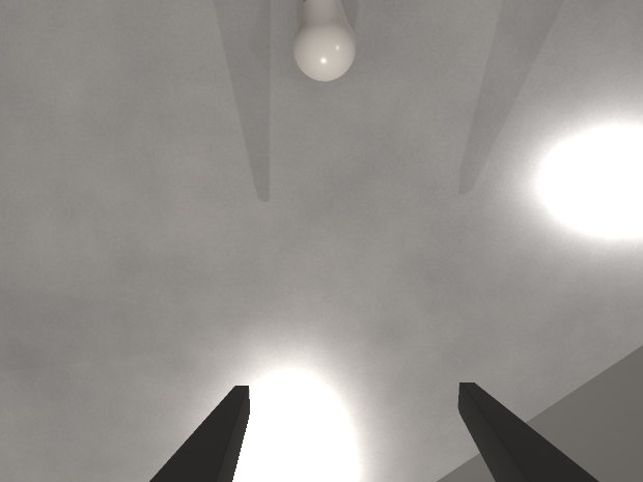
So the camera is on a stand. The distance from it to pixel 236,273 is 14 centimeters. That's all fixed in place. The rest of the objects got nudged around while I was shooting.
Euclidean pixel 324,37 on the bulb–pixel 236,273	8 centimeters.
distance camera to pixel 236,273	14 centimeters.
